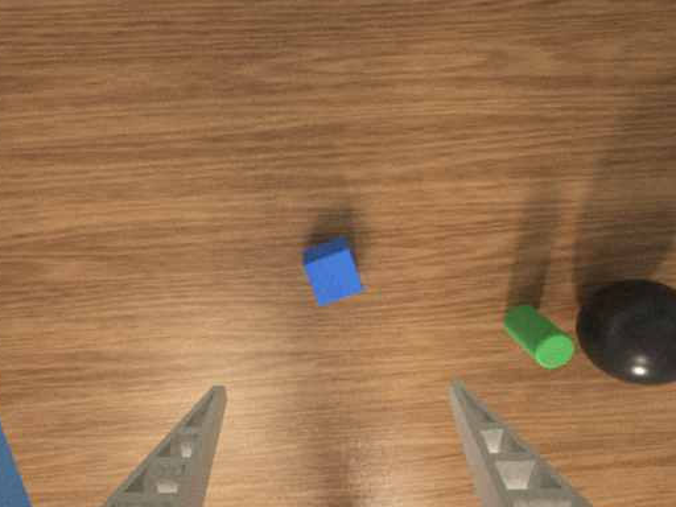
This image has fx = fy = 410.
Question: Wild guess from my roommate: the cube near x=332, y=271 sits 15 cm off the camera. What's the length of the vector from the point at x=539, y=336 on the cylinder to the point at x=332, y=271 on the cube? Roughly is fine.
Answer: In the real scene, the point at x=539, y=336 on the cylinder and the point at x=332, y=271 on the cube are separated by 13 cm, point to point.

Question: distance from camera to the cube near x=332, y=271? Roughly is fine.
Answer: In camera coordinates, the cube near x=332, y=271 has a depth of 24 cm.

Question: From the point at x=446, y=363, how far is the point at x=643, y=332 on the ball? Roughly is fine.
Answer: The vector from the point at x=643, y=332 on the ball to the point at x=446, y=363 has a length of 12 cm.

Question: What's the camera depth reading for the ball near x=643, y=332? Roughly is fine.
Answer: The z-distance from the camera to the ball near x=643, y=332 is 24 cm.

